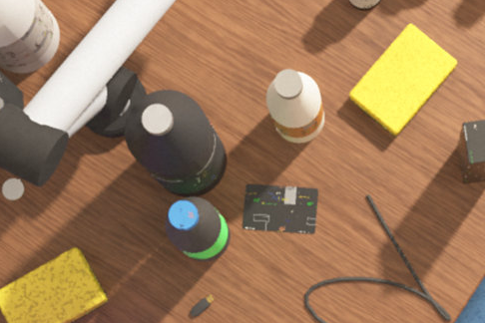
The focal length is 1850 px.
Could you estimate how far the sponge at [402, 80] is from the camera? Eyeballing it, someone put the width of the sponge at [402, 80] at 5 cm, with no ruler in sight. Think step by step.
Real size ≈ 7.5 cm
Endpoints: (378, 59), (427, 100)
Size in the image = sqrt((427 - 378)^2 + (100 - 59)^2) = 64 px
Depth = focal length * real size / size in the image = 1850 * 7.5 / 64 = 216.8 cm
